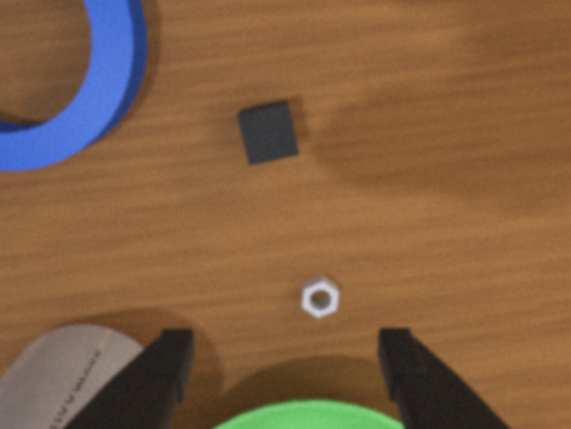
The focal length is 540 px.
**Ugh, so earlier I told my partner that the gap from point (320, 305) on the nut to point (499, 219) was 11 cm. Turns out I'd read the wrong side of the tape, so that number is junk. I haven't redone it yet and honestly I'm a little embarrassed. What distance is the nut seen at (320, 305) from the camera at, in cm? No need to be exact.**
About 26 cm.

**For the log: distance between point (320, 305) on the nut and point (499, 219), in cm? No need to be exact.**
It comes to 9 cm.

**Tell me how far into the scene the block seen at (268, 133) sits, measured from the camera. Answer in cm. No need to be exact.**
22 cm from the camera.

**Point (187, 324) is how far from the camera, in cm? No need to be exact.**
It's roughly 27 cm from the lens.

